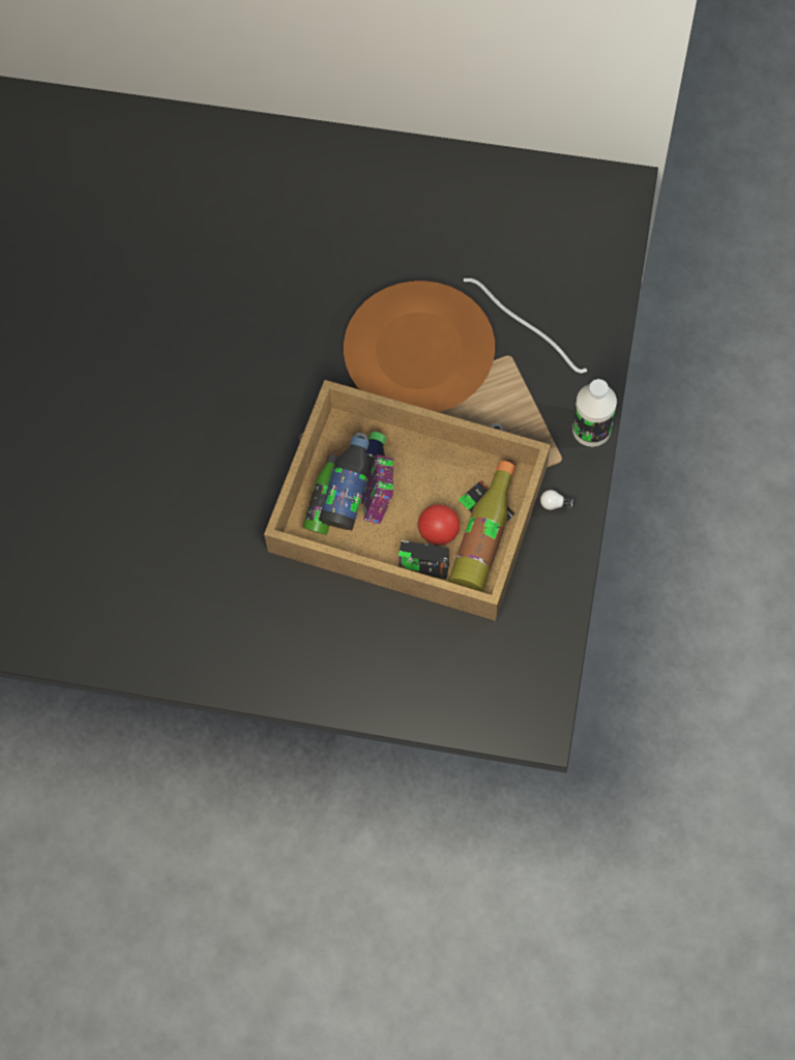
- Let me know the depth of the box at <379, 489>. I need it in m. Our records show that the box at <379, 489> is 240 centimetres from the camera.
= 2.4
